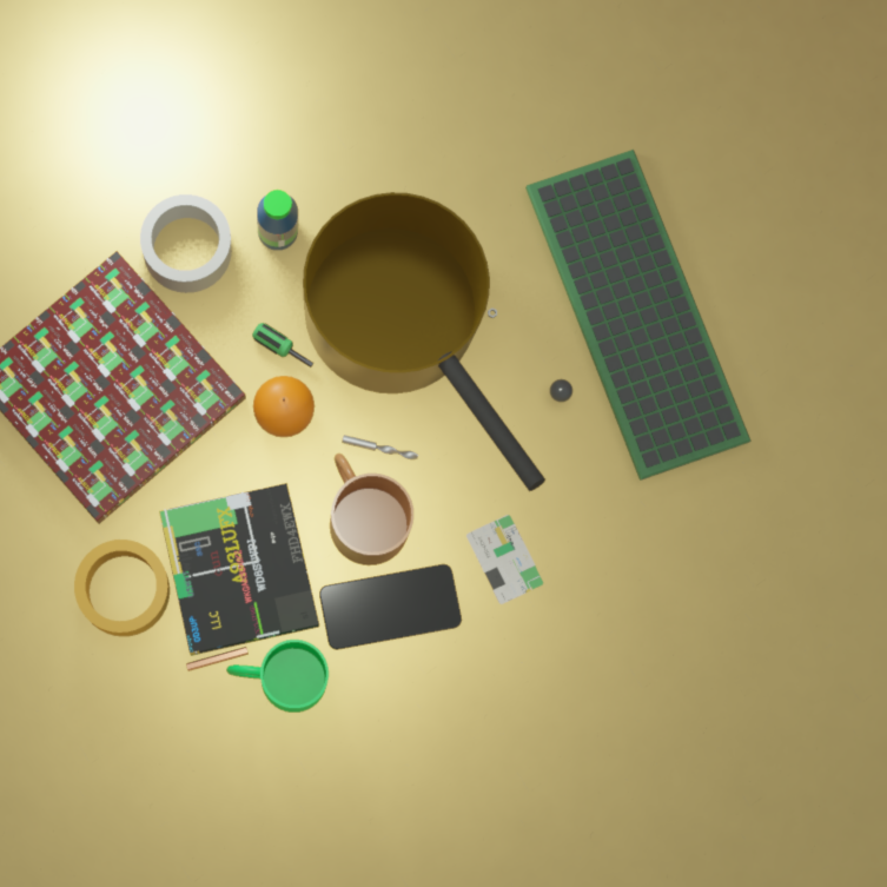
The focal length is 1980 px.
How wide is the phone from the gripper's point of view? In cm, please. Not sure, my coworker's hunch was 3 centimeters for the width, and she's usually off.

7

